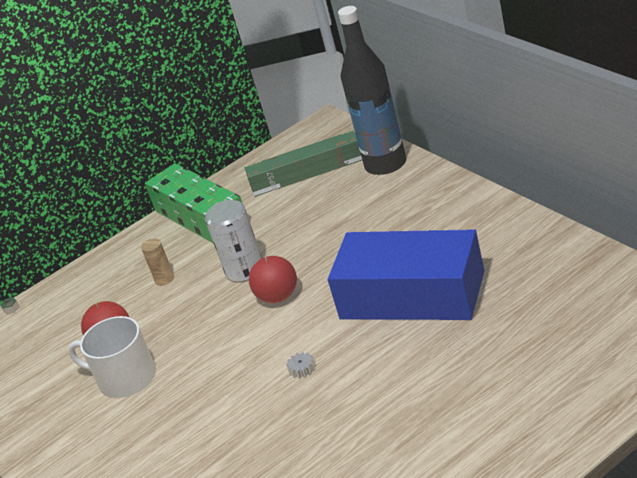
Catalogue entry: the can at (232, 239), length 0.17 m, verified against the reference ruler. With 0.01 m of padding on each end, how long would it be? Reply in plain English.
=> Going by the figure you gave, it's 0.19 m.
